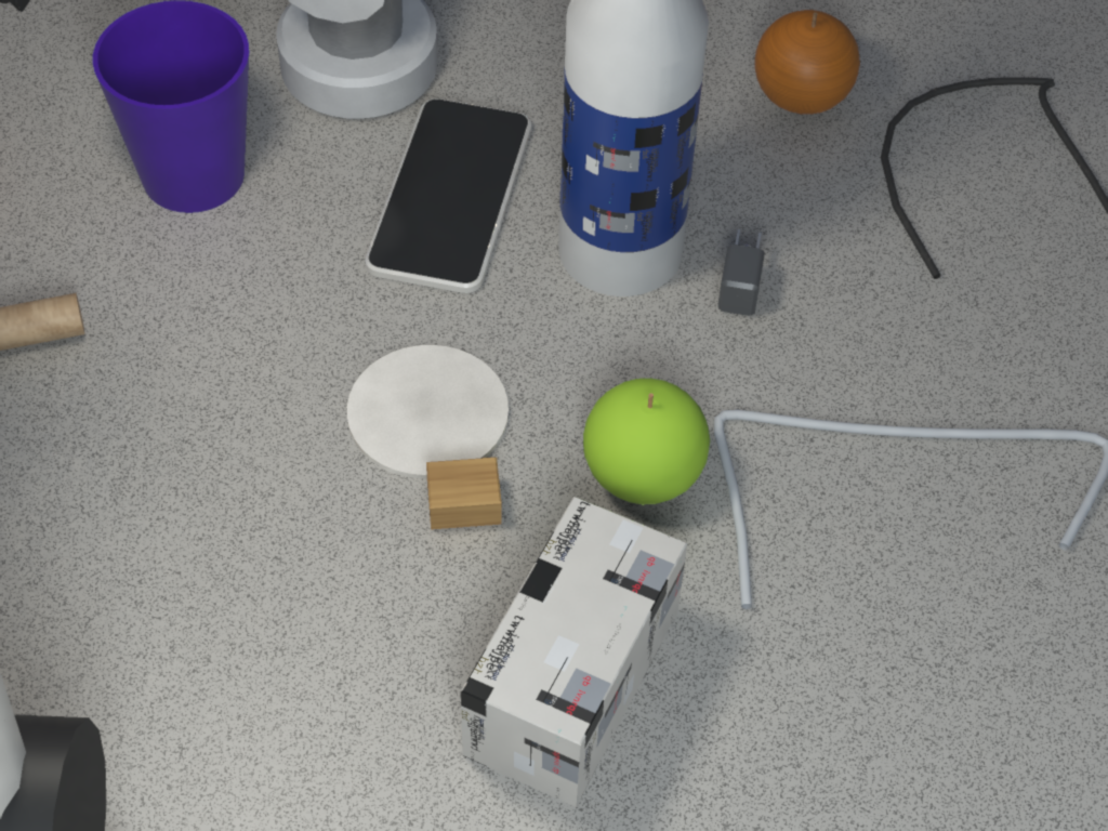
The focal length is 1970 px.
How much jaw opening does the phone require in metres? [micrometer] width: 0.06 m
0.06 m wide.
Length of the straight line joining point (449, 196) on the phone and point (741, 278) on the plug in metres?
It comes to 0.158 m.
